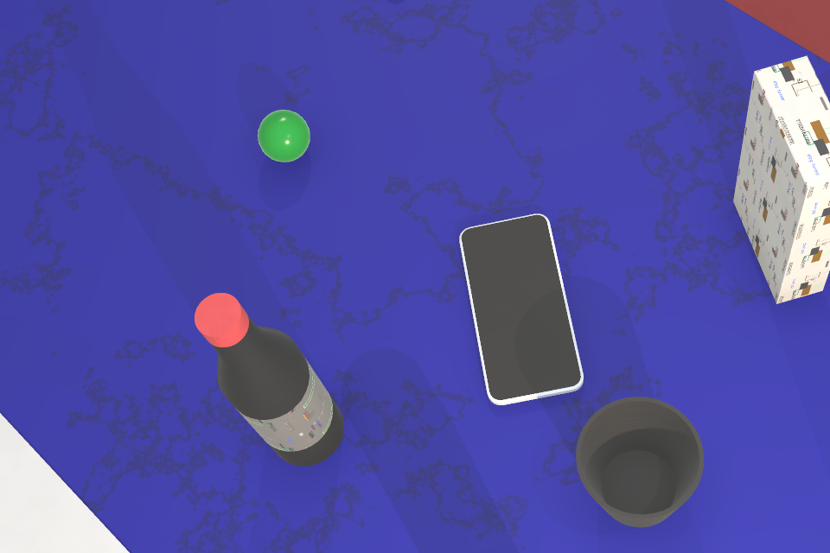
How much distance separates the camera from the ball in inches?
40.5 inches
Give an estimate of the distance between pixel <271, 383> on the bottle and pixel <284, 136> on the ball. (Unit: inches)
11.5 inches
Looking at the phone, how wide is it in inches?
2.9 inches
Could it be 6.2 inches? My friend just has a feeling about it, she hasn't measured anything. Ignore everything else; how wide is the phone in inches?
2.9 inches
